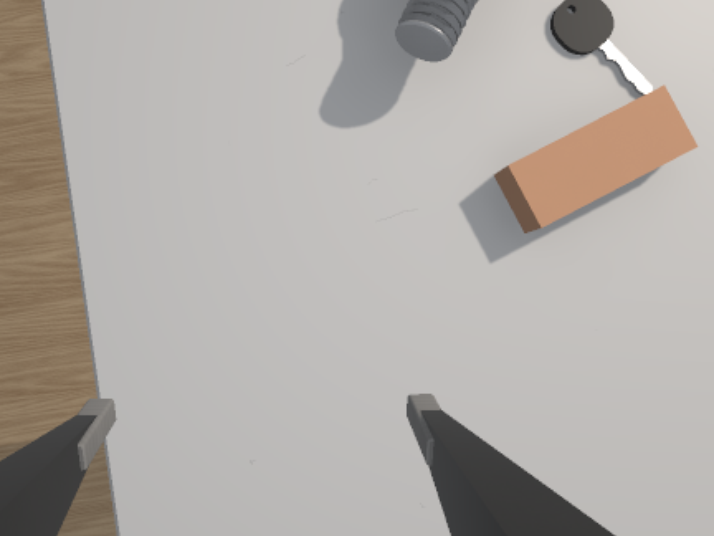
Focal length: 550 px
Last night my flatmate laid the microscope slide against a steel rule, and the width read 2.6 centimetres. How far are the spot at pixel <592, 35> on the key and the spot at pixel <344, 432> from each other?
~21.1 centimetres

